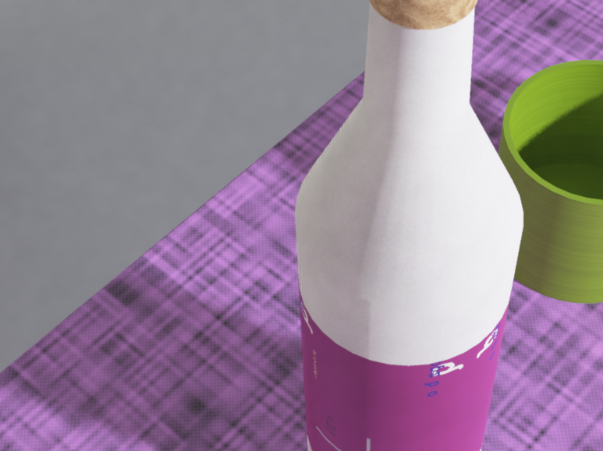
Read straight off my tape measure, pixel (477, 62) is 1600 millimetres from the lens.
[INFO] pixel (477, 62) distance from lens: 1600 millimetres
